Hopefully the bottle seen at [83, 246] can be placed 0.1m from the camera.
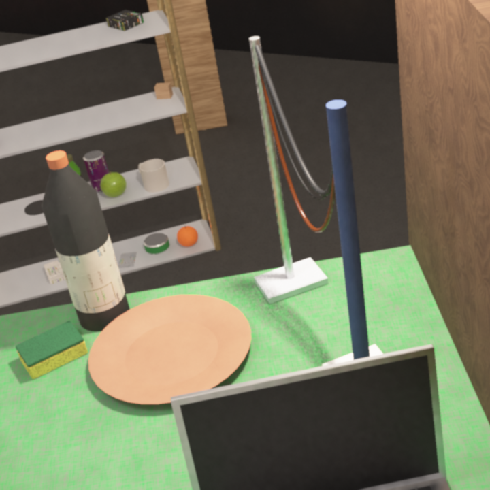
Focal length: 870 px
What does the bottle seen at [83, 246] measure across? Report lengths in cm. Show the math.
Depth ≈ 137.6 cm
Opposite edges: (55, 248), (107, 231)
Size in pixels = √((107 − 55)² + (248 − 231)²) = 55 px
Physical size = depth × size in pixels ÷ focal length = 137.6 × 55 ÷ 870 = 8.7 cm
